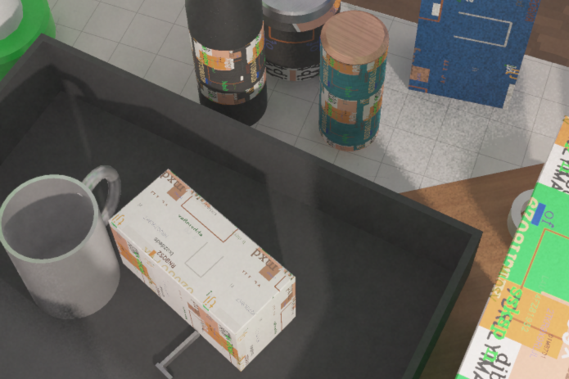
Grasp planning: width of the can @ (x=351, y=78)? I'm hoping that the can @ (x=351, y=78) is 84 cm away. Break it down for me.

Depth ≈ 81.3 cm
Edges: (319, 80), (383, 81)
Span in the image = √((383 − 319)² + (81 − 80)²) = 64 px
Focal length ≈ 1020 px
Physical span = depth × span in the image / focal length = 81.3 × 64 / 1020 = 5.1 cm
